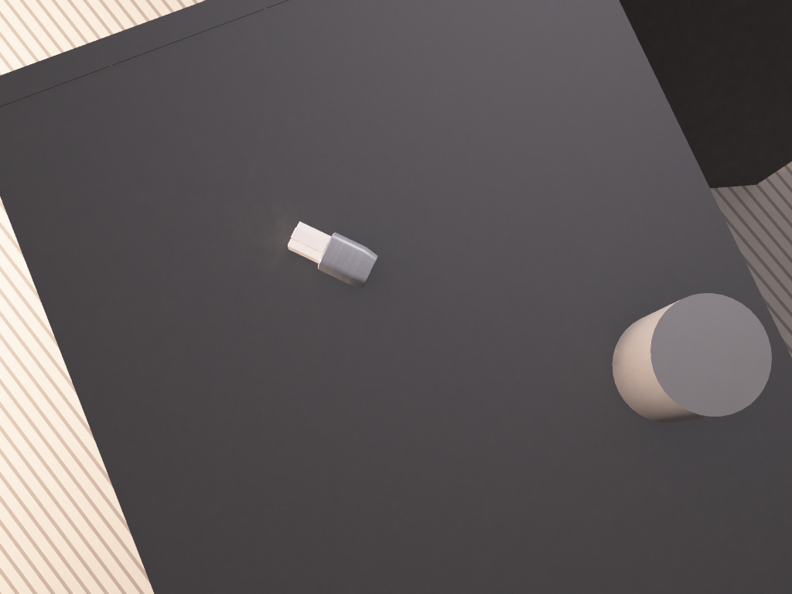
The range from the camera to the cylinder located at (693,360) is 0.393 m.
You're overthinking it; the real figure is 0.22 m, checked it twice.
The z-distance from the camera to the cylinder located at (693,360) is 0.22 m.
